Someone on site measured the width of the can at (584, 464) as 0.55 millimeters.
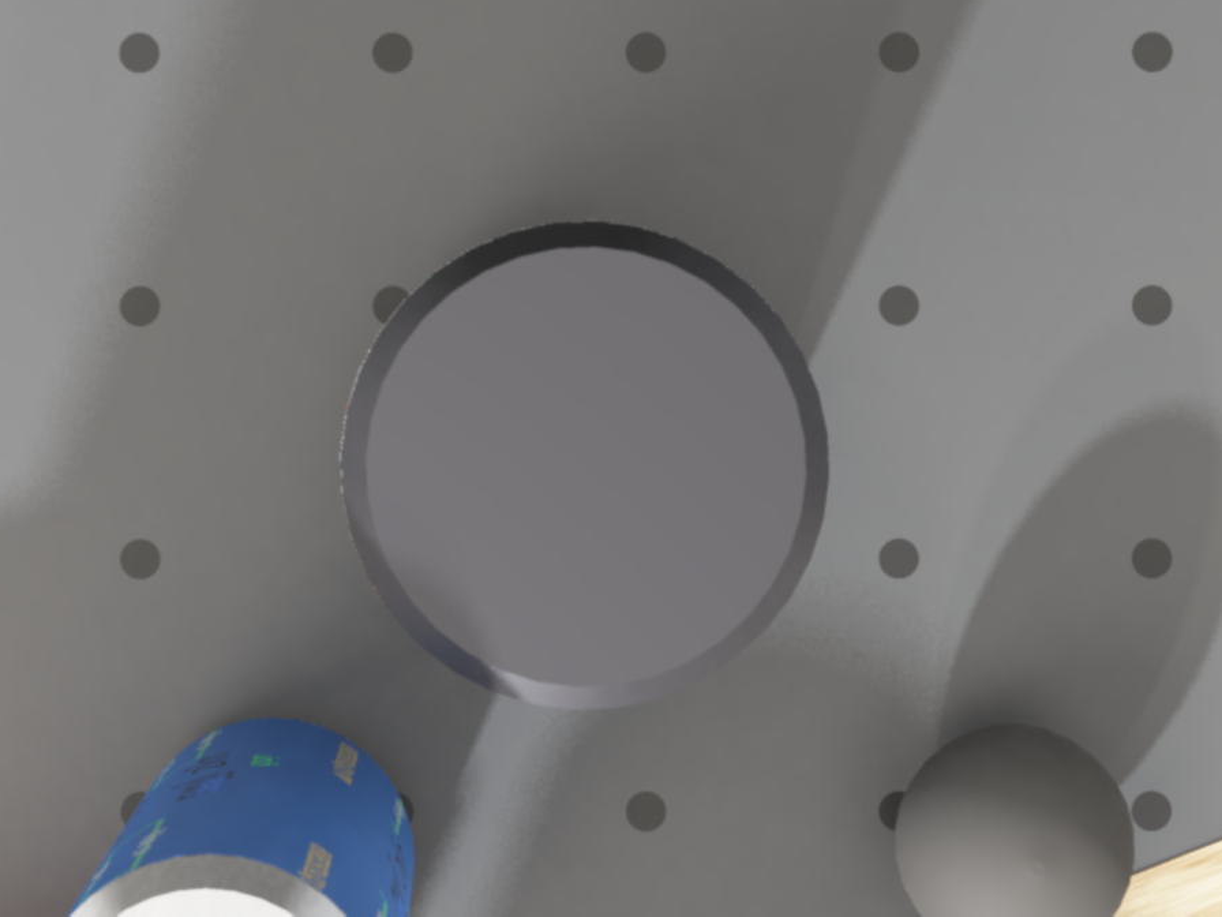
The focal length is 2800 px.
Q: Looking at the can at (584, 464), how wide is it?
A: That 0.55 millimeters doesn't fit this picture. I'd estimate 73 millimeters.
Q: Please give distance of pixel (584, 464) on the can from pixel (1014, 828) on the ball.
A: 123 millimeters.
